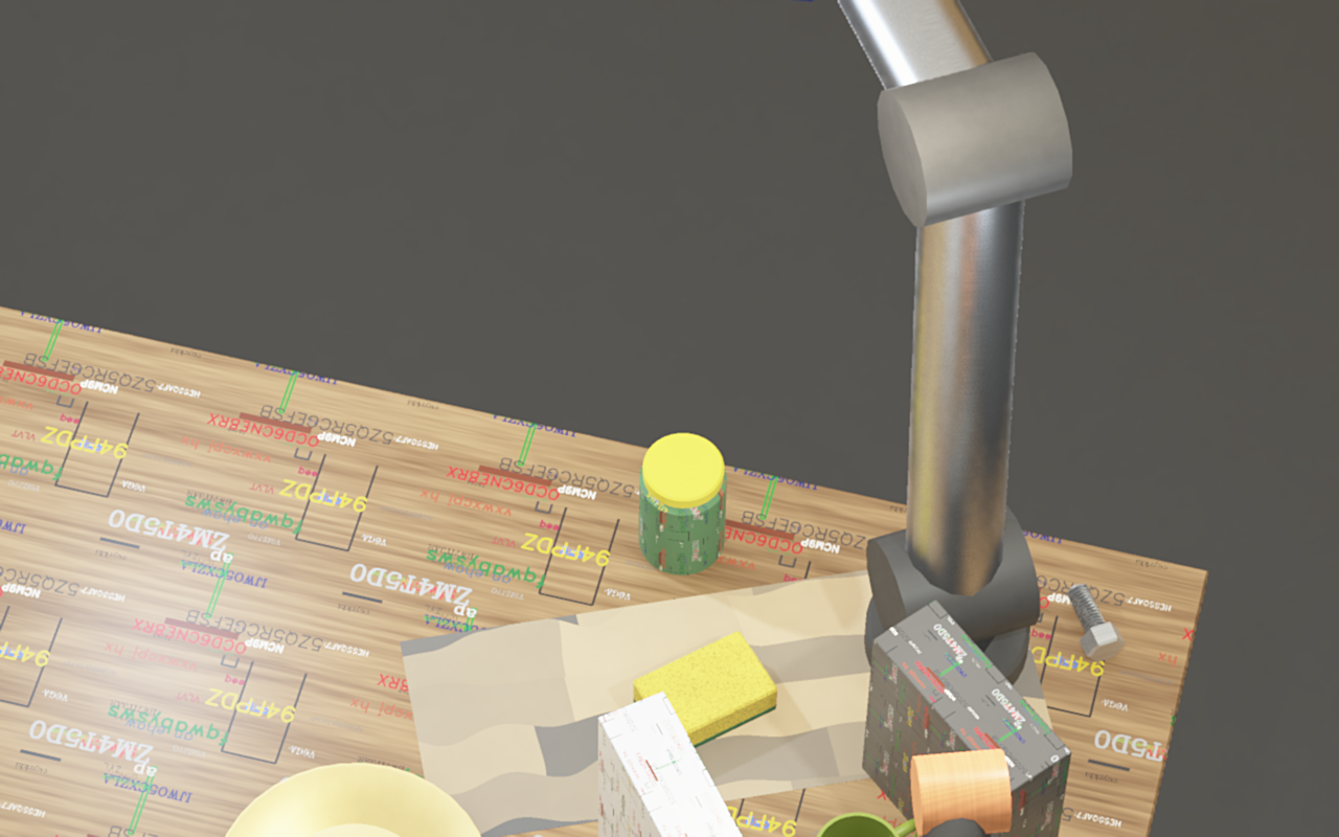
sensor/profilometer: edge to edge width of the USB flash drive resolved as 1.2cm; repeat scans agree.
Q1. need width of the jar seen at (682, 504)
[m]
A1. 0.07 metres

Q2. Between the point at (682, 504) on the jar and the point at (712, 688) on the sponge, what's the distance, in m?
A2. 0.16 metres

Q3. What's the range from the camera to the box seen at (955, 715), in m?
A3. 4.01 metres

